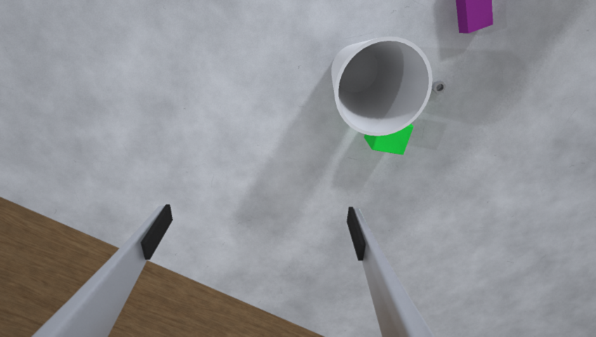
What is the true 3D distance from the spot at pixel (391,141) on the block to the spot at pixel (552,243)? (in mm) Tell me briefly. ~360mm
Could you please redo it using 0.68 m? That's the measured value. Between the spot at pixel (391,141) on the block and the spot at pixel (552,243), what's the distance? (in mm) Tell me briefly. According to the information above, 680mm.
